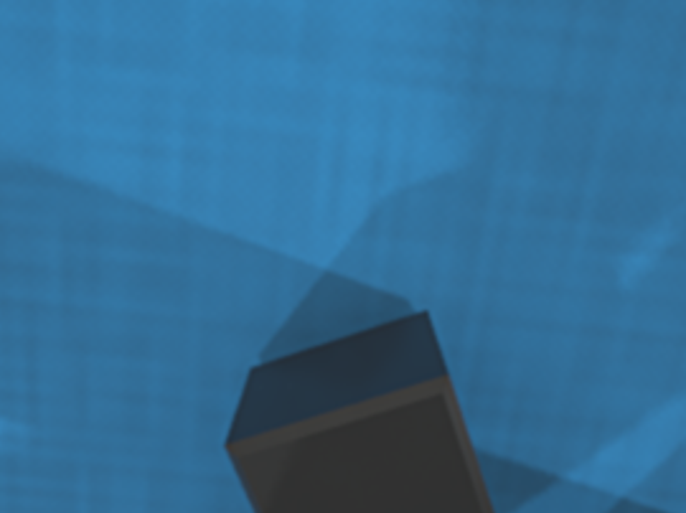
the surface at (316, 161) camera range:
10 cm
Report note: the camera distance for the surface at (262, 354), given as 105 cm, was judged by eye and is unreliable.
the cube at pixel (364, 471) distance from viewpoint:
8 cm
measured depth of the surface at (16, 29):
10 cm
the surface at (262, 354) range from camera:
11 cm
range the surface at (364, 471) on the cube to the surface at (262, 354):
3 cm
